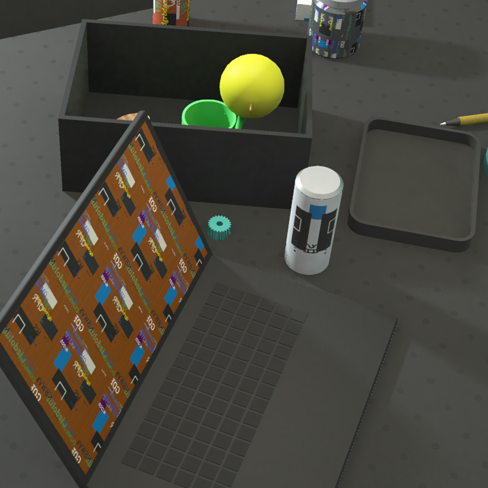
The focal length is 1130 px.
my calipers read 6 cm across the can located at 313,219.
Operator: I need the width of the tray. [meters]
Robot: 0.18
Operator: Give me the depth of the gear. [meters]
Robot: 1.59
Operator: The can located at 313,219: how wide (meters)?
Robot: 0.06
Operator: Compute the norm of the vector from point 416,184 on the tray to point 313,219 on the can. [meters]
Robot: 0.28
